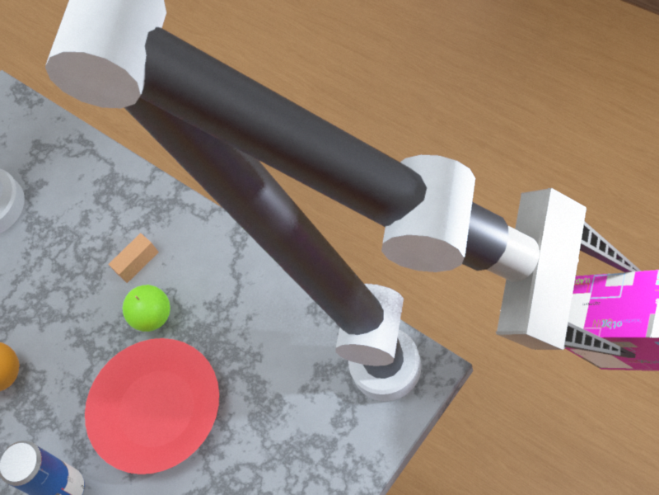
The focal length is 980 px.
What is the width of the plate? The plate measures 179 millimeters across.
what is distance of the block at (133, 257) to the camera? The camera is separated from the block at (133, 257) by 1361 millimeters.
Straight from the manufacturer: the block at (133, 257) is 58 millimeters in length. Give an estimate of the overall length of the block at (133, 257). The true length of the block at (133, 257), not its pixel size, is 58 millimeters.
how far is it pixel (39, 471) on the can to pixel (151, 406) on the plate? The straight-line distance between pixel (39, 471) on the can and pixel (151, 406) on the plate is 174 millimeters.
